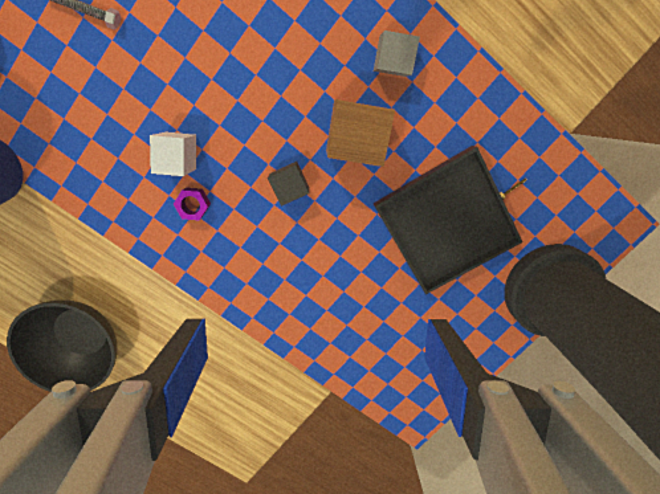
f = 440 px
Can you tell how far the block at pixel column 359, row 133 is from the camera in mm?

The camera is 329 mm from the block at pixel column 359, row 133.

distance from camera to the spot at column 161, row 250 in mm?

It's 408 mm away.

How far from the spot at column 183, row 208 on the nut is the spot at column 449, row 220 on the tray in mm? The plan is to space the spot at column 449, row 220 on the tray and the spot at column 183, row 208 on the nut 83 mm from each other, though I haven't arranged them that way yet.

The distance is about 240 mm.

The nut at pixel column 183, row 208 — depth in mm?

Depth: 387 mm.

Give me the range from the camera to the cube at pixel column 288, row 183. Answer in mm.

Roughly 366 mm from the viewpoint.

